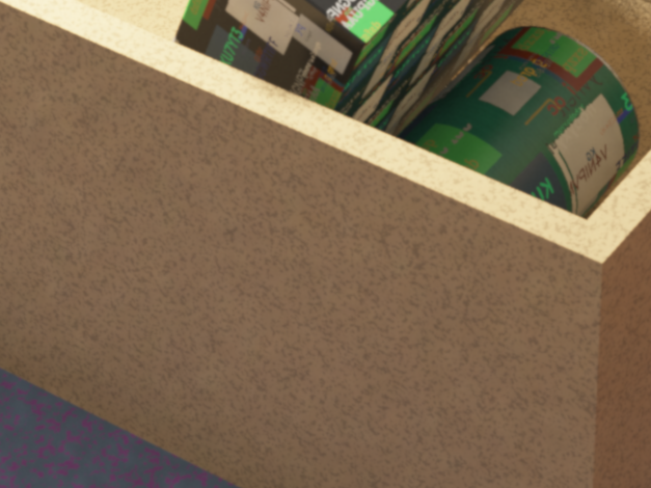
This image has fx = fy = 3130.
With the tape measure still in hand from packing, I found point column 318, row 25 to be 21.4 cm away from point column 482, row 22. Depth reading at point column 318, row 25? About 104.8 cm.
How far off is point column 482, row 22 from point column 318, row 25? 21.4 cm.
